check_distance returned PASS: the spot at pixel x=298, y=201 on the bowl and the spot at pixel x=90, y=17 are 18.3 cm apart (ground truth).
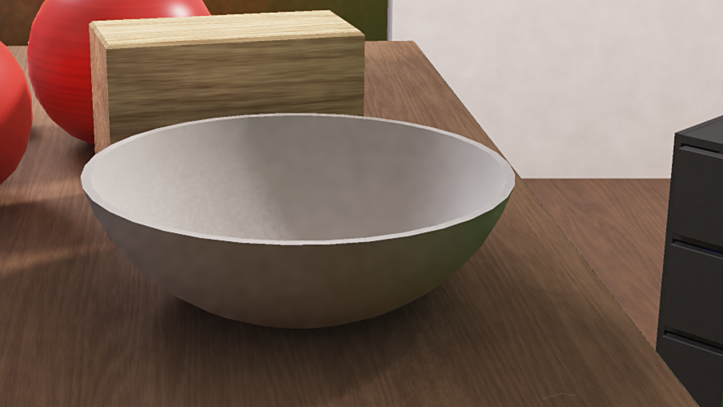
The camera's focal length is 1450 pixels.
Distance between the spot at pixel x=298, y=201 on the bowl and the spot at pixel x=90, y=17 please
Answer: 18.3 cm.
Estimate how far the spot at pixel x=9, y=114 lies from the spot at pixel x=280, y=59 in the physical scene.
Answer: 13.9 cm.
